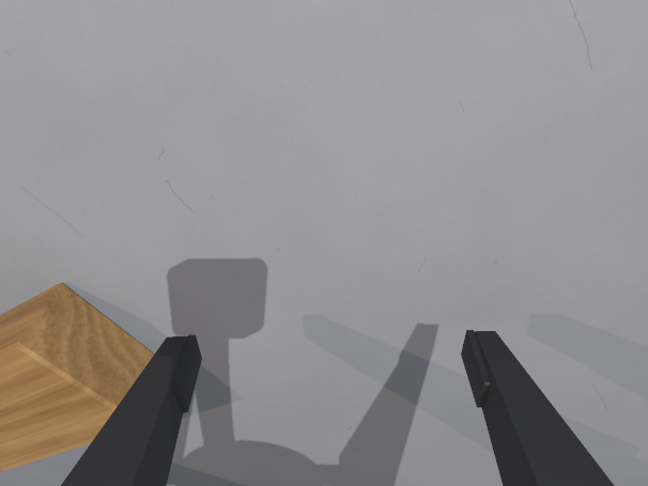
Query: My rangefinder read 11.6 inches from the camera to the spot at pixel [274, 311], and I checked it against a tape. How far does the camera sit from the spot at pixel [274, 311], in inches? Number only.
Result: 11.6
